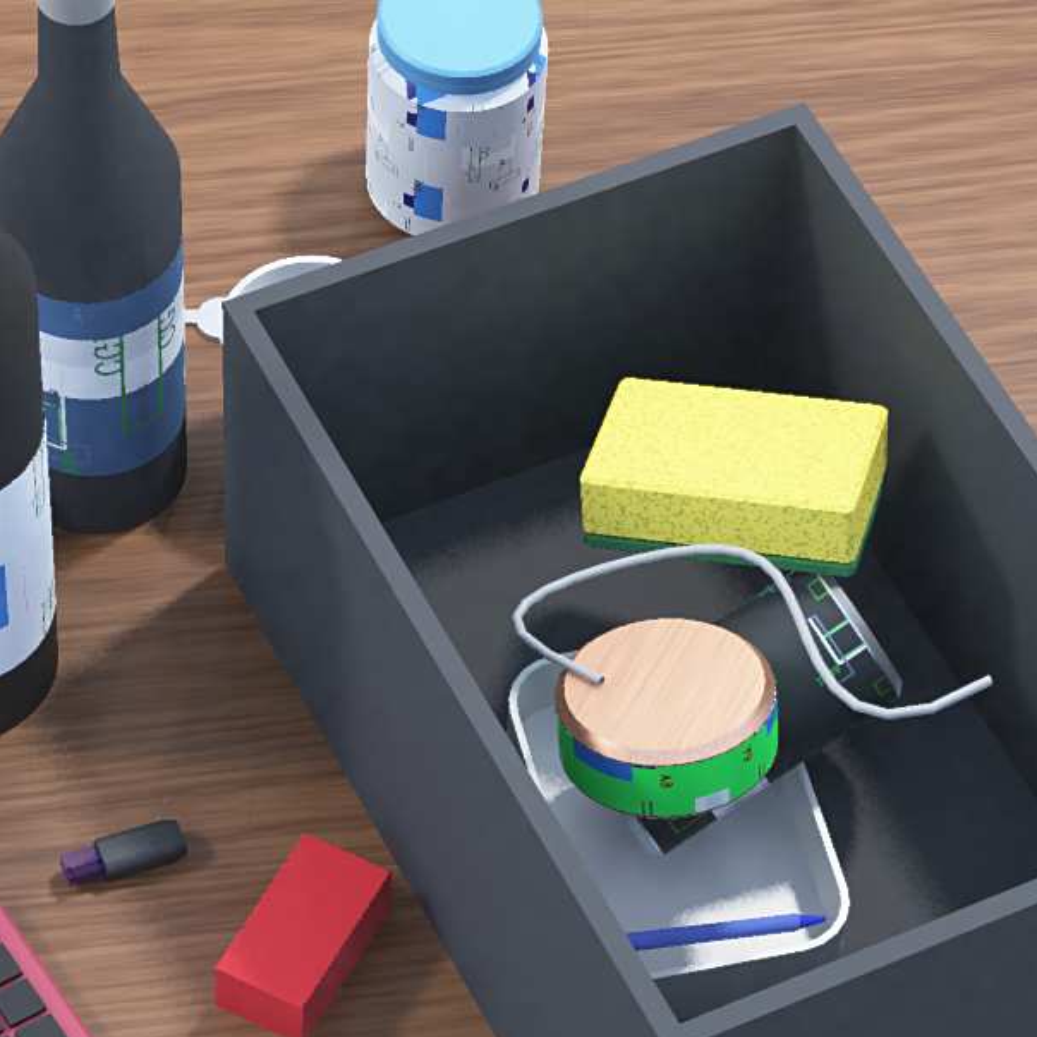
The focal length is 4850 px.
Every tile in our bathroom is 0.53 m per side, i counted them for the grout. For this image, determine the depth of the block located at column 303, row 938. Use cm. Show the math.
Actual size: about 7.9 cm
Opposite edges: (250, 1020), (355, 856)
Apparent size = sqrt((355 - 250)^2 + (1020 - 856)^2) = 195 px
Depth = focal length * actual size / apparent size = 4850 * 7.9 / 195 = 196.5 cm
